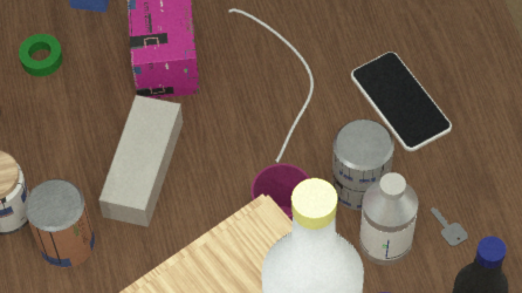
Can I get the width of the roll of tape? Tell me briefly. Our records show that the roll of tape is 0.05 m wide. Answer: Using the given value, 0.05 m.
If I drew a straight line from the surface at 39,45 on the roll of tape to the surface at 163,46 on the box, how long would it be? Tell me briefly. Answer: I get 0.19 m.
